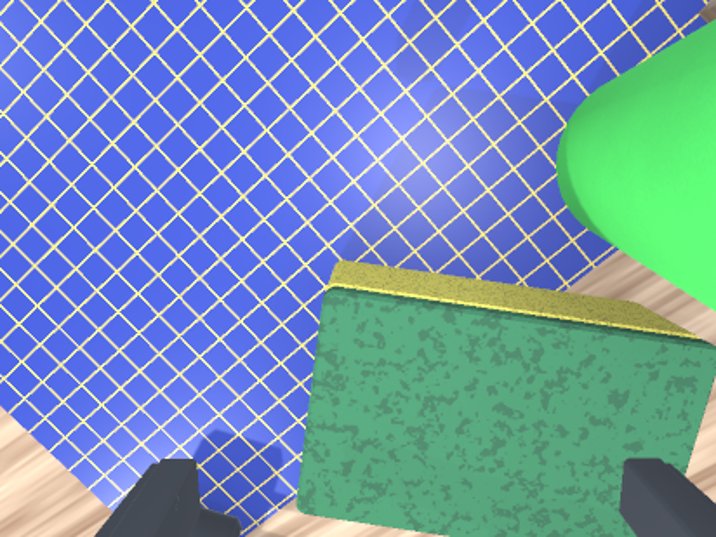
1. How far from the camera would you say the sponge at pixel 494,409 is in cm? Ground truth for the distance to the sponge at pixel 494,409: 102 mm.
10.2
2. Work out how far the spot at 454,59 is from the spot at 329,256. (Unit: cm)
6
